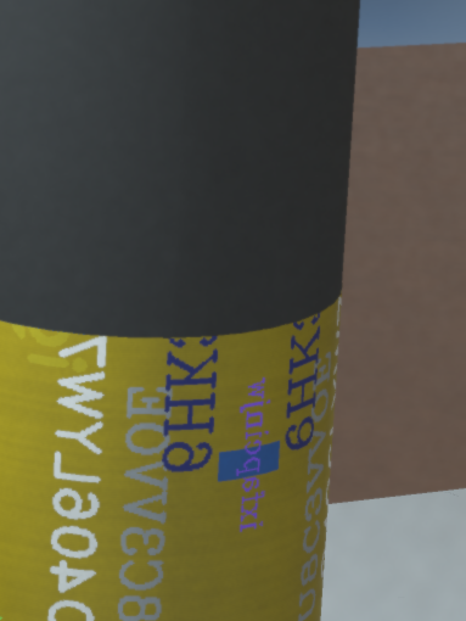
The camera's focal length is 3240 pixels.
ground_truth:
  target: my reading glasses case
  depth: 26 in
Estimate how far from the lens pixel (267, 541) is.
Roughly 25.4 in.
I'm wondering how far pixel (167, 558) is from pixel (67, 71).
Roughly 3.9 in.
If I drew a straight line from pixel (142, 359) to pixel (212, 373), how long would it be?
Roughly 0.6 in.
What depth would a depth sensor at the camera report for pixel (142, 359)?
Roughly 24.4 in.
